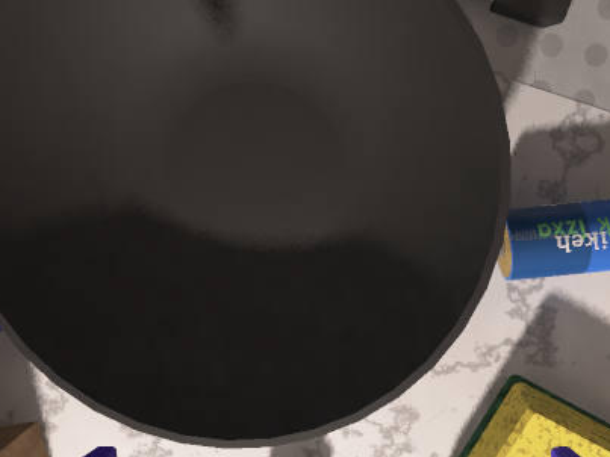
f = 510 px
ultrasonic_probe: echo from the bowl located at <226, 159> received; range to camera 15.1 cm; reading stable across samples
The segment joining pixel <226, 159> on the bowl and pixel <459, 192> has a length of 6.7 cm.
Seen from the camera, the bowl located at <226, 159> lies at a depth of 15.1 cm.
